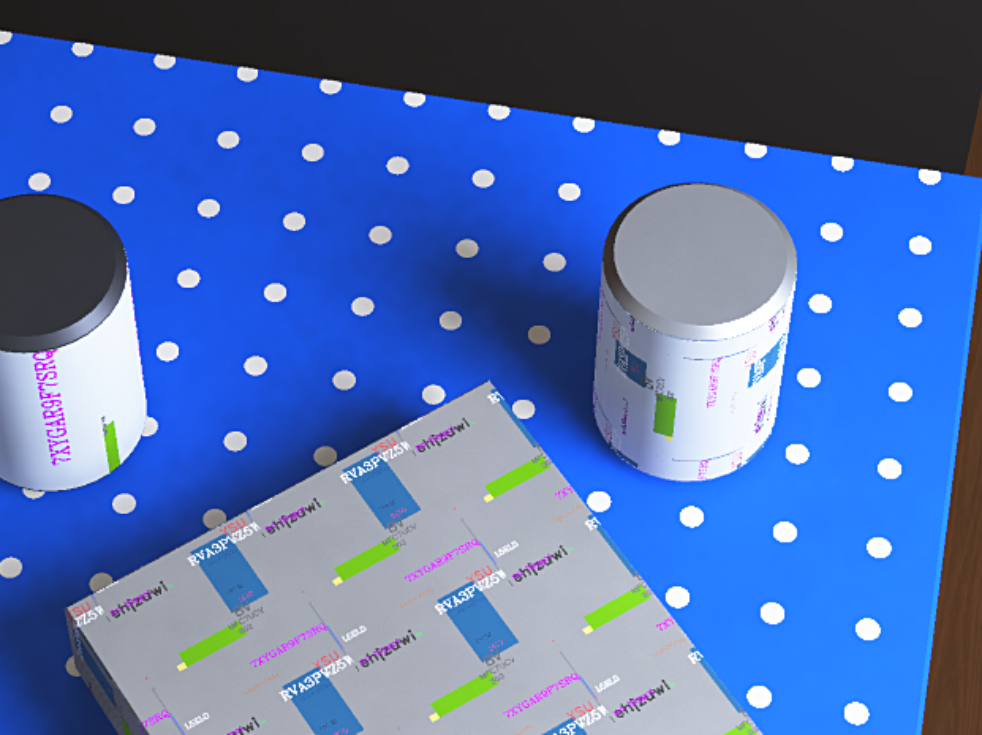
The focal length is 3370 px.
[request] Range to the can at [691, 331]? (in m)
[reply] The camera is 1.26 m from the can at [691, 331].
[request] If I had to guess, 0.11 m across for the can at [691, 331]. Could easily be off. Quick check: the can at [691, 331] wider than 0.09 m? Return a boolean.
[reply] false
